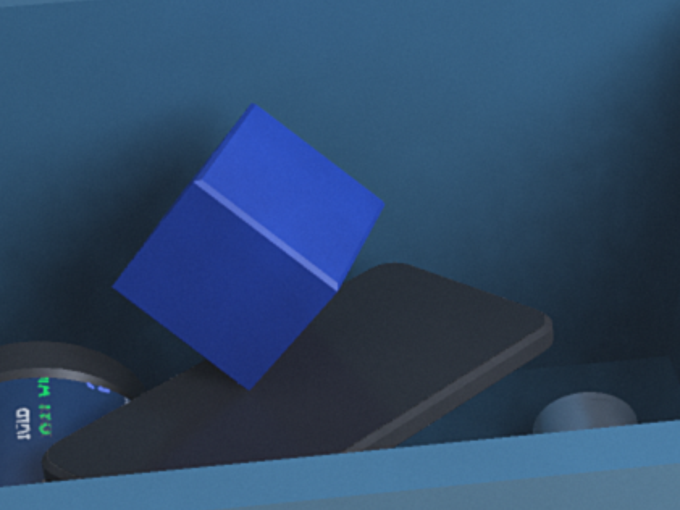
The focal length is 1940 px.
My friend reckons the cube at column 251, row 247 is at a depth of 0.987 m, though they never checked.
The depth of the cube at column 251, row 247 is 0.514 m.
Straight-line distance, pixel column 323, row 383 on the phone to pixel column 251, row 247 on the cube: 0.049 m.
